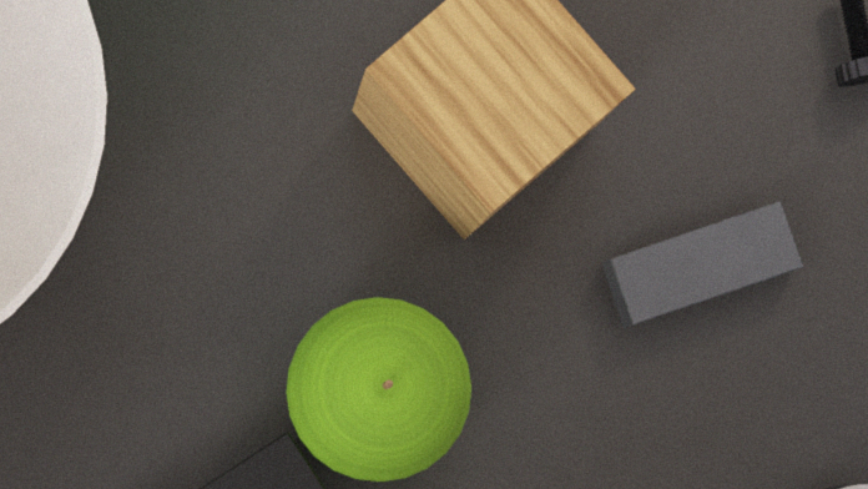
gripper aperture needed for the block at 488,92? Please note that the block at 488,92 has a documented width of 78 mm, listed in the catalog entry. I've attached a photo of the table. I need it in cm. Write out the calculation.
Actual span ≈ 7.8 cm (from the question)
So the width is 7.8 cm.
